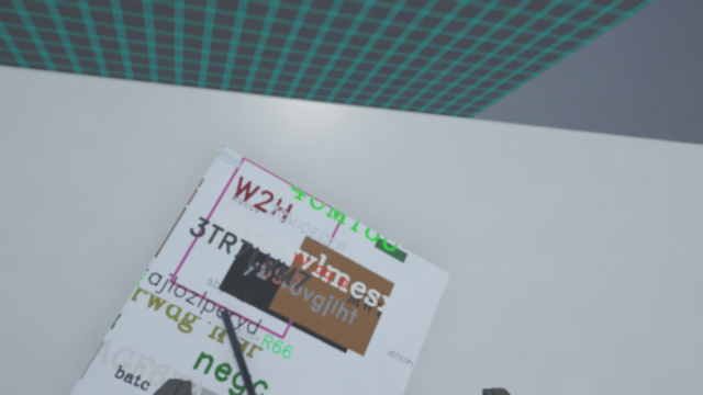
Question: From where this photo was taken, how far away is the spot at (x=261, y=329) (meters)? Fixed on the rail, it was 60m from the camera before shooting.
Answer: It looks closer to 0.237m, so I'd double-check that 60m.

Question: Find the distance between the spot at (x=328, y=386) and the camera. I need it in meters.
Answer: 0.241m

